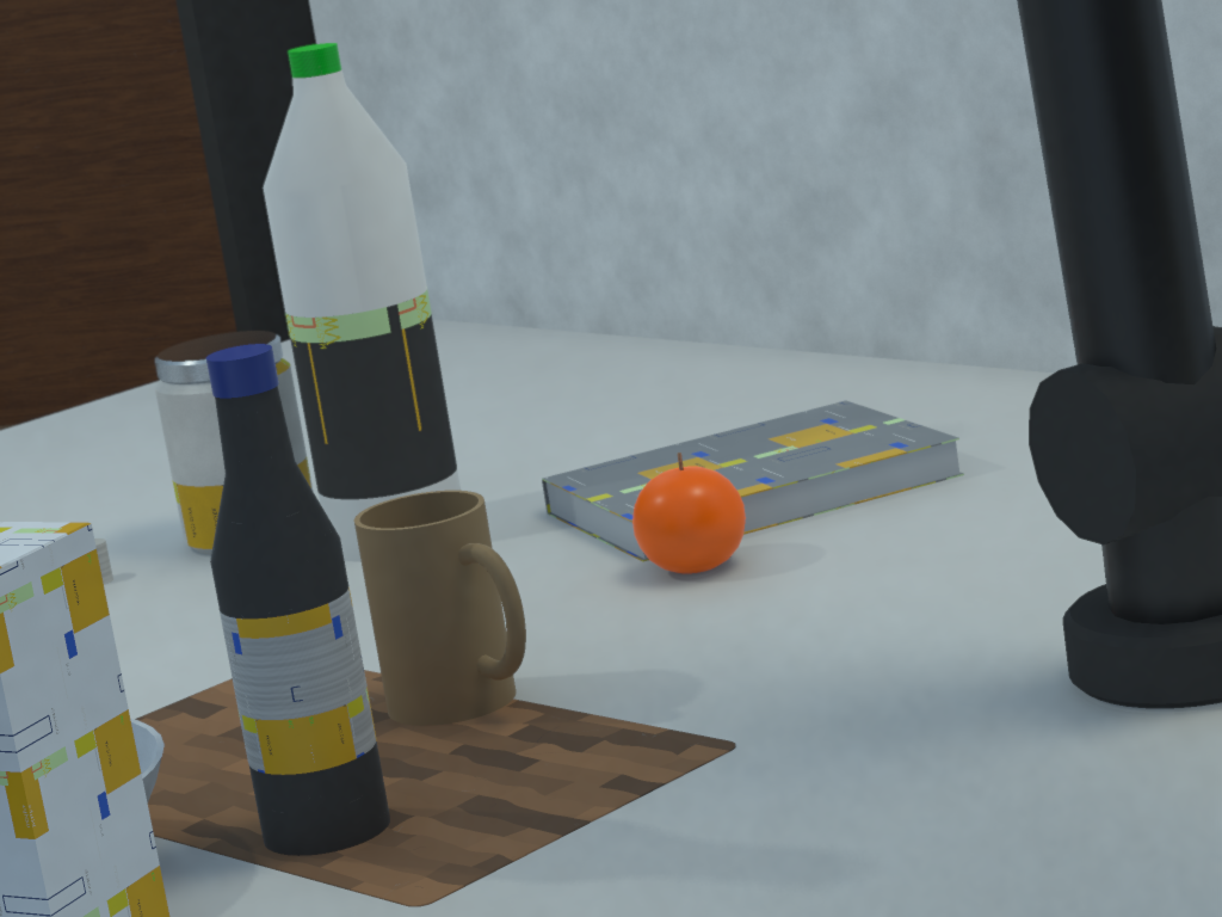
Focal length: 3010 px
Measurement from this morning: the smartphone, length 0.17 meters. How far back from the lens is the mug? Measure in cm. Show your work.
Physical size ≈ 12.3 cm
Edges: (425, 492), (465, 719)
Size in pixels = √((465 − 425)² + (719 − 492)²) = 230 px
Depth = focal length × physical size / size in pixels = 3010 × 12.3 / 230 = 161.0 cm
